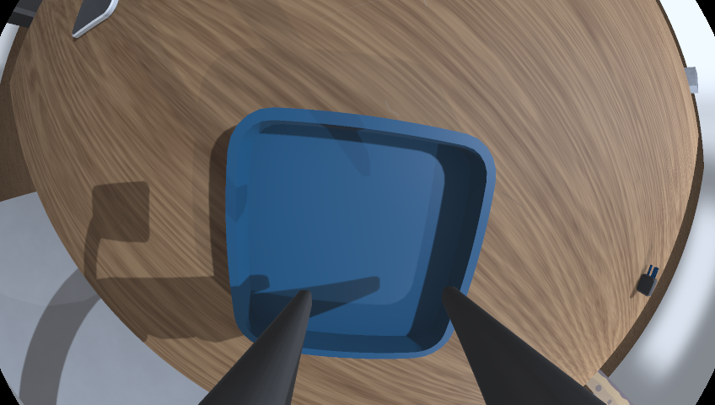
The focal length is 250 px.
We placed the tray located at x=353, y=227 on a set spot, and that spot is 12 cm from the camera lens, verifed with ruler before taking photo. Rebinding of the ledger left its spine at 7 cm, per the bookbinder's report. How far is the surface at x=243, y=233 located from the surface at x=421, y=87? 11.4 cm
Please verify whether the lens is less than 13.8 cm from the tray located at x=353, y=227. Yes
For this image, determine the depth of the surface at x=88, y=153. 10.2 cm
